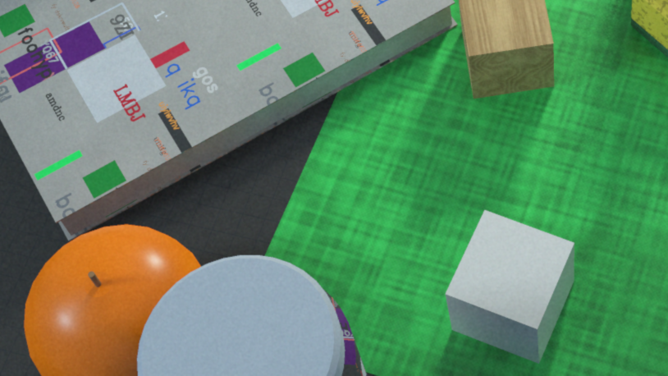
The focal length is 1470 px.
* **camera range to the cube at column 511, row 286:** 0.61 m
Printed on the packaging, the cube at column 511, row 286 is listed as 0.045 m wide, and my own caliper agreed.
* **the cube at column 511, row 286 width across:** 0.045 m
